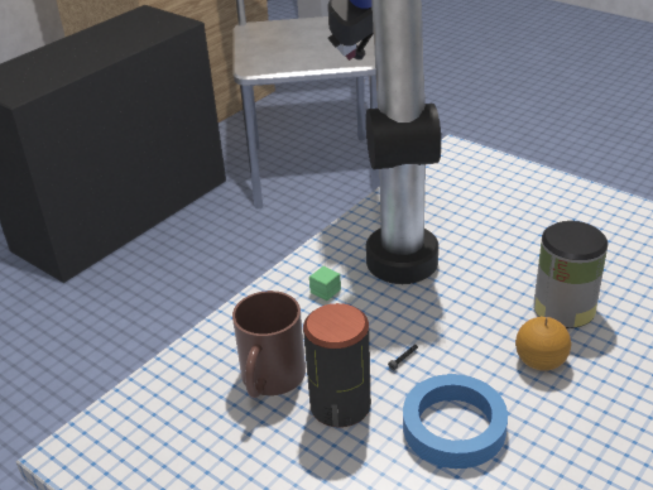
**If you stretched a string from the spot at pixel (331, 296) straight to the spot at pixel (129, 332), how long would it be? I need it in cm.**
133.2

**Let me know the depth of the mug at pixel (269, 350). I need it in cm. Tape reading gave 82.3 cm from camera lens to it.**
82.3

